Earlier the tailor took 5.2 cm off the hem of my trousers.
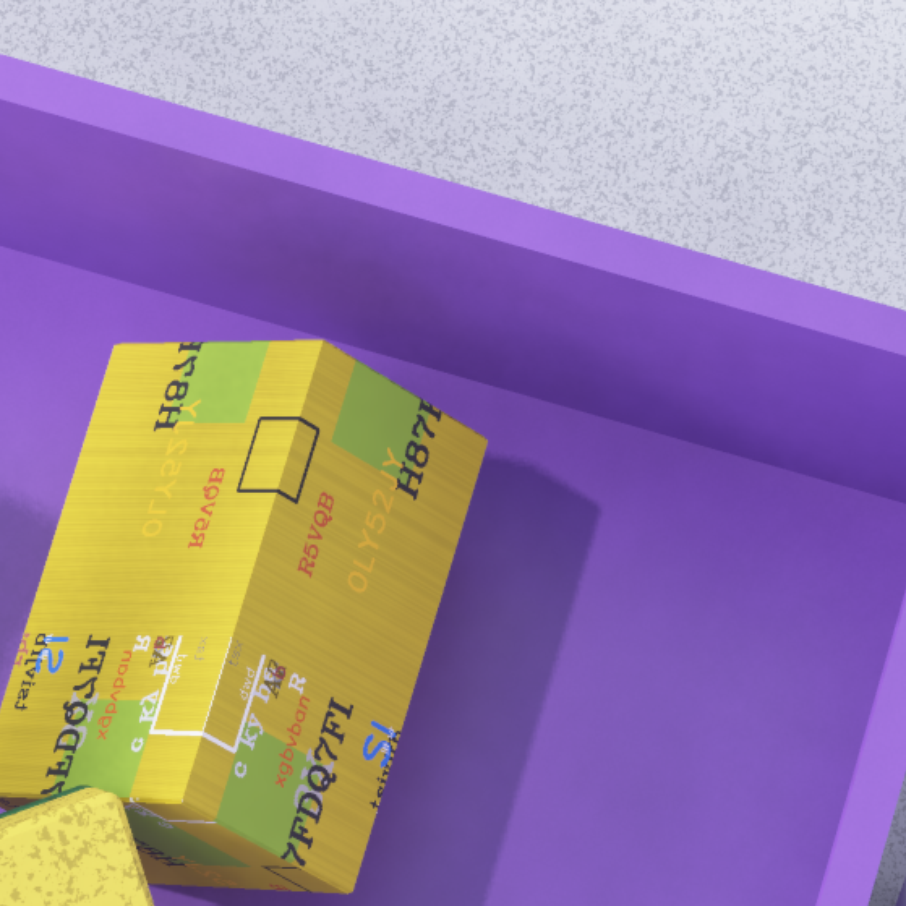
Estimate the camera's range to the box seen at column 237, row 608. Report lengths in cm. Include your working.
Actual span ~ 9.6 cm
Edge pixels: (49, 553), (419, 667)
Span in pixels = sqrt((419 - 49)**2 + (667 - 553)**2) = 387 px
Focal length ~ 8180 px
Distance = focal length * actual span / span in pixels = 8180 * 9.6 / 387 = 202.9 cm
